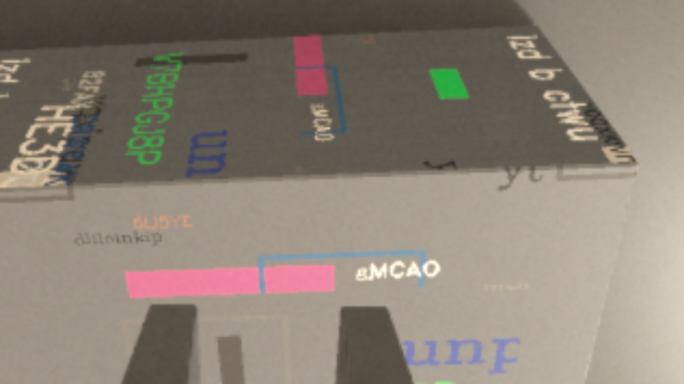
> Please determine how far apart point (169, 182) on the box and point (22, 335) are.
70 mm
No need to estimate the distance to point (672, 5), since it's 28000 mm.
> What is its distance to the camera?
About 290 mm, going by the photo. Is 28000 mm a typo?
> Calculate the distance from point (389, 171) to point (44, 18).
143 mm
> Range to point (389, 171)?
207 mm
